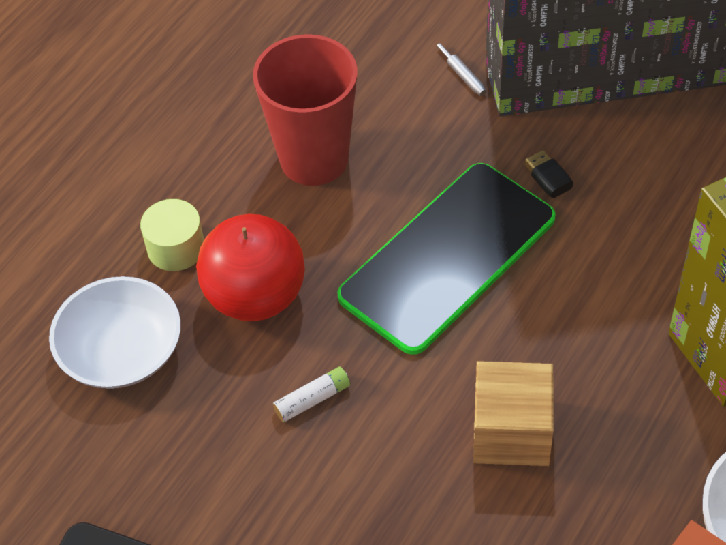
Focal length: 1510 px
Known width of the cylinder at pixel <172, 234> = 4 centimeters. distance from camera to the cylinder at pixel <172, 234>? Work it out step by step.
Actual span ≈ 4.0 cm (given)
Opposite edges: (144, 242), (201, 228)
Apparent span = √((201 − 144)² + (242 − 228)²) = 59 px
Distance = focal length × actual span ÷ apparent span = 1510 × 4.0 ÷ 59 = 102.4 cm
